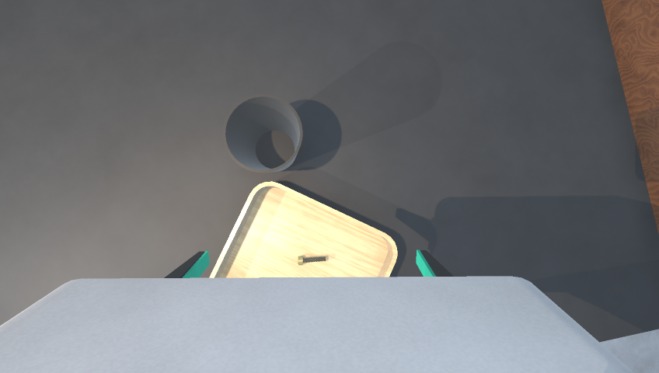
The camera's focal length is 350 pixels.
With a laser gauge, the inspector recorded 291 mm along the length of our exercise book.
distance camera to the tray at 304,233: 487 mm
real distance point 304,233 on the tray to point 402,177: 158 mm
